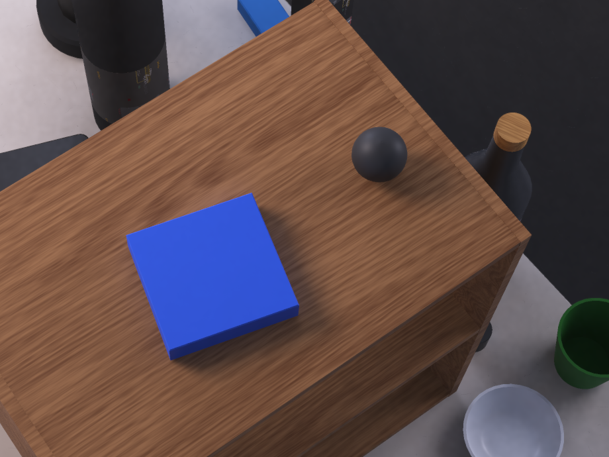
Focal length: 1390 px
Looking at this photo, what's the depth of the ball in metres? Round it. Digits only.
1.05
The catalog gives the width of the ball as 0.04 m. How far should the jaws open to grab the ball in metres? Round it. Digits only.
0.04
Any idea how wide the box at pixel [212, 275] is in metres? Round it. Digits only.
0.1
